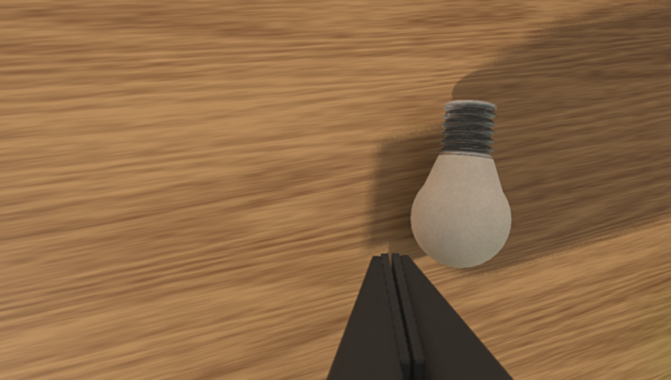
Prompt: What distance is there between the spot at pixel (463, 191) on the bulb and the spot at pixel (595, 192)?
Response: 6.9 cm

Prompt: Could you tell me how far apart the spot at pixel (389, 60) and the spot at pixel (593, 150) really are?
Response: 7.7 cm

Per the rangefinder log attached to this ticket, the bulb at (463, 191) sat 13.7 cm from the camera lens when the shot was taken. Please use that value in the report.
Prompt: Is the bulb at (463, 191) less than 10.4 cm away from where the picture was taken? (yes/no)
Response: No

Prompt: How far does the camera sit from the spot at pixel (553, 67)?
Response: 17.6 cm

